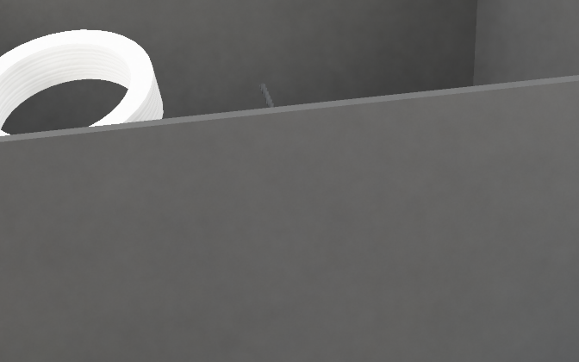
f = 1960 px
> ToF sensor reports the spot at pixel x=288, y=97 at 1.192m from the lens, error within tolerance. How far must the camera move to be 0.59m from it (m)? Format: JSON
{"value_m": 0.602}
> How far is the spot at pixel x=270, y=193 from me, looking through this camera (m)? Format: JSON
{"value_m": 0.876}
